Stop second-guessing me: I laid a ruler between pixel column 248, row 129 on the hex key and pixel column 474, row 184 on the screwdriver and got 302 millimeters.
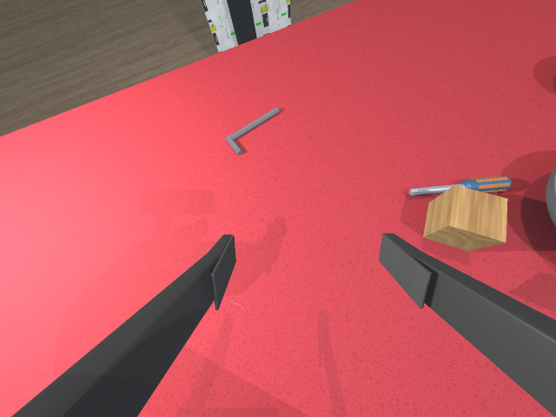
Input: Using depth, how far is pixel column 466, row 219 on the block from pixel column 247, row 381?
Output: 267 millimeters.
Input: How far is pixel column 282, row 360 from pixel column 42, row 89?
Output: 3281 millimeters.
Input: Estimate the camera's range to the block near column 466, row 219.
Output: 198 millimeters.
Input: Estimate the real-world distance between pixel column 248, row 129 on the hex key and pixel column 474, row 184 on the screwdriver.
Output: 302 millimeters.
